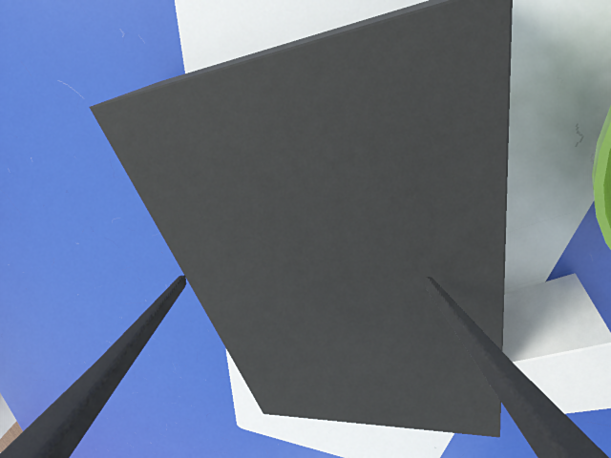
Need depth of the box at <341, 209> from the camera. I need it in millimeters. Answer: The depth is 151 millimeters.
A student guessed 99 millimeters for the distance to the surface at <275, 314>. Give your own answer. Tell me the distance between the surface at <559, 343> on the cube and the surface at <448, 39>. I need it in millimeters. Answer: I'd say 161 millimeters.
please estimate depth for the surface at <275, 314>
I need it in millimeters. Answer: About 200 millimeters from the camera.
